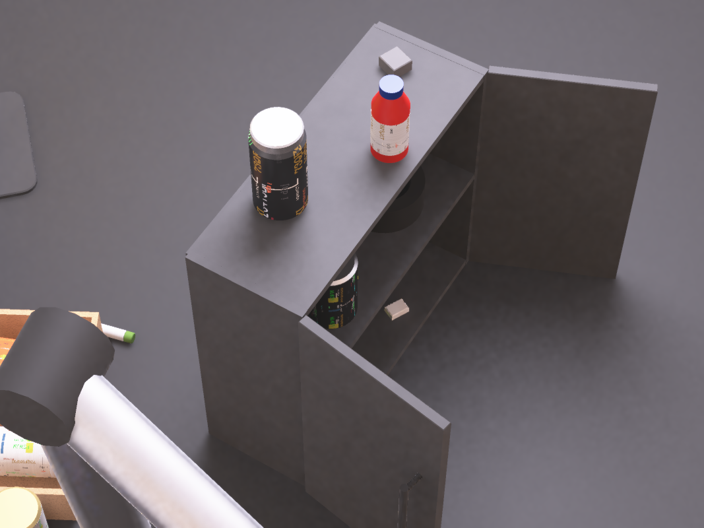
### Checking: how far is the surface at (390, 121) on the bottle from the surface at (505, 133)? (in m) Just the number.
0.3

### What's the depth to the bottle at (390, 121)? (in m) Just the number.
2.07

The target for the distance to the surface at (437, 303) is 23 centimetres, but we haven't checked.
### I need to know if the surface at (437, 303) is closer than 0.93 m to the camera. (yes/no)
no

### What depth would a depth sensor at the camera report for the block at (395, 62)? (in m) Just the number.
2.21

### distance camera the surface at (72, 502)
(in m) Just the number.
1.95

